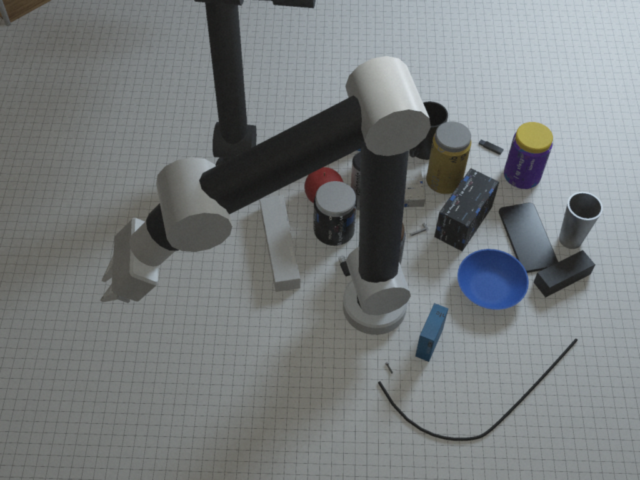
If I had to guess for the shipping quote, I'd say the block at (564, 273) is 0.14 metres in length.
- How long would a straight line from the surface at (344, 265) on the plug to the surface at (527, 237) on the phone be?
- ~0.37 metres.
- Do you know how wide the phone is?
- ~0.08 metres.
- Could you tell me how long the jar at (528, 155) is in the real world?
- ~0.14 metres.
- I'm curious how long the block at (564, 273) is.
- ~0.12 metres.
